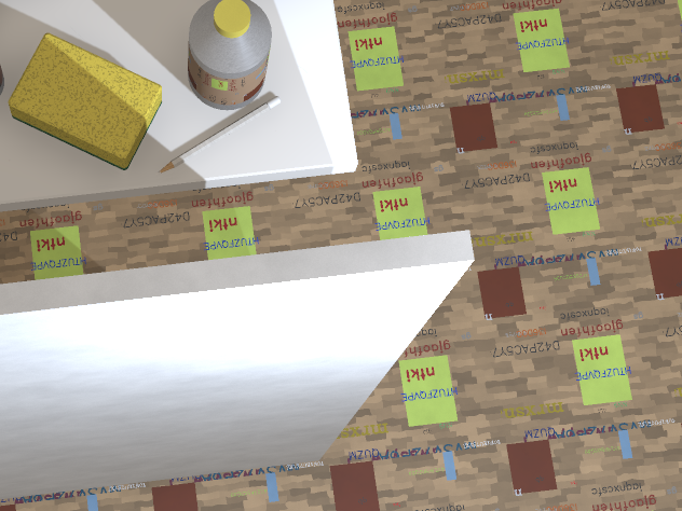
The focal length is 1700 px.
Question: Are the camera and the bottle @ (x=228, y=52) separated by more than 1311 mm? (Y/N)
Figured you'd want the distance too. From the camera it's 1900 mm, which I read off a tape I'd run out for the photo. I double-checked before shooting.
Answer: Y.

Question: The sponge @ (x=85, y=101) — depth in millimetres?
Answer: The distance from the camera to the sponge @ (x=85, y=101) is 1979 mm.

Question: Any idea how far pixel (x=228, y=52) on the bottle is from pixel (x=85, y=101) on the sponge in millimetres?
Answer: The direct distance between pixel (x=228, y=52) on the bottle and pixel (x=85, y=101) on the sponge works out to 196 mm.

